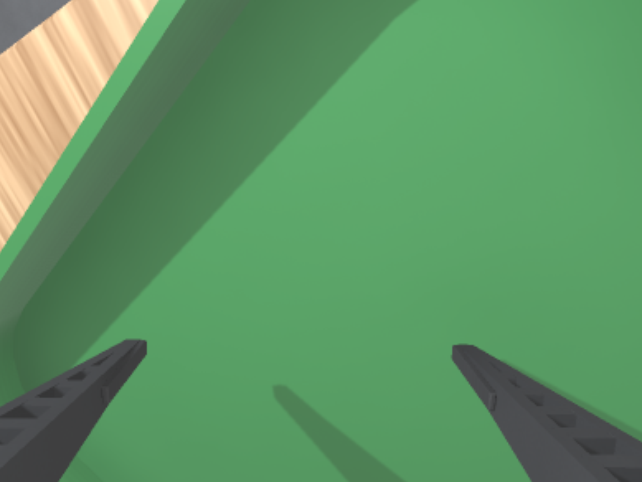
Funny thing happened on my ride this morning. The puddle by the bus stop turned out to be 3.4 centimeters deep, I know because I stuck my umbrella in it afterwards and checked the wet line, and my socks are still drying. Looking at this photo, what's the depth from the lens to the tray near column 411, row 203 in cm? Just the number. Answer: 14.9
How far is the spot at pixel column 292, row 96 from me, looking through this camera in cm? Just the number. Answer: 14.7
